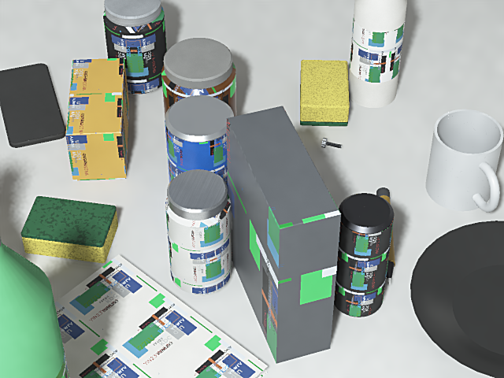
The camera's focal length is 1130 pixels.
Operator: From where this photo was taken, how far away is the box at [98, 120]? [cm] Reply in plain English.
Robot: In camera coordinates, the box at [98, 120] has a depth of 125.2cm.
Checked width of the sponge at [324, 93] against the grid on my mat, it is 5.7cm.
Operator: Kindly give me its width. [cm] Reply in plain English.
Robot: Measured across, the sponge at [324, 93] comes to 5.7cm.
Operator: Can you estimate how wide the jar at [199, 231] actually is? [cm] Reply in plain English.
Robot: Edge to edge, the jar at [199, 231] spans 6.1cm.
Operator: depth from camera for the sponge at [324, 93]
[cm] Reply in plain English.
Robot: The distance from the camera to the sponge at [324, 93] is 133.9cm.
